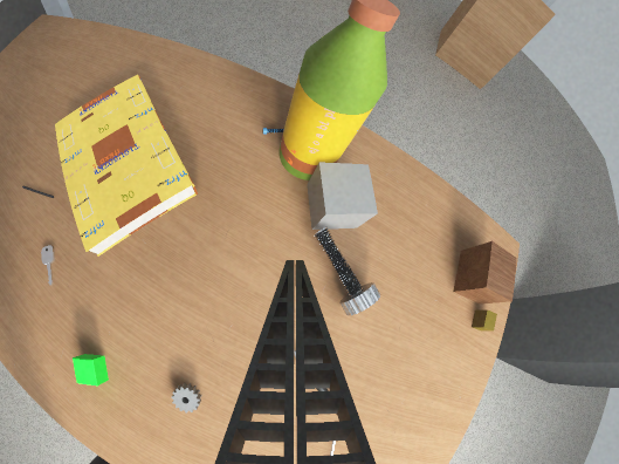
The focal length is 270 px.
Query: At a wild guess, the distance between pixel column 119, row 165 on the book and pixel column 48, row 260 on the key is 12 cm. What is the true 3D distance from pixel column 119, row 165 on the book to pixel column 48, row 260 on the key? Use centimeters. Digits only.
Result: 14
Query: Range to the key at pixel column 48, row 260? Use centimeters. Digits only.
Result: 19.4
